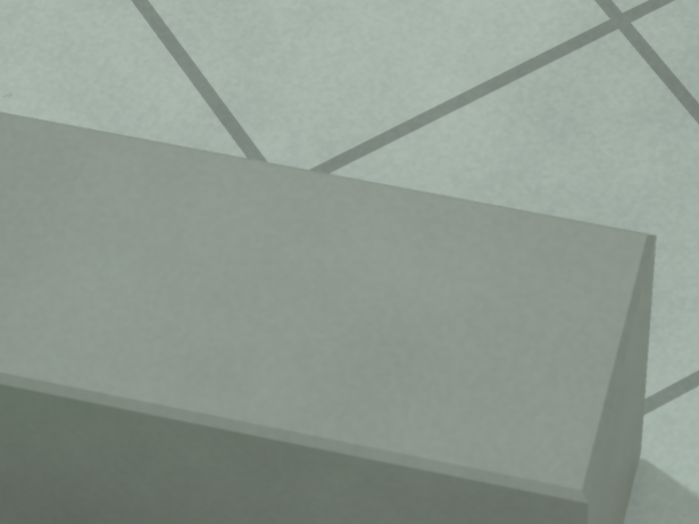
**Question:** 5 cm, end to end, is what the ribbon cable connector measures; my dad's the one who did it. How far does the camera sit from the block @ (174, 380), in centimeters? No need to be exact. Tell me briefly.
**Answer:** Estimated at 34 cm.

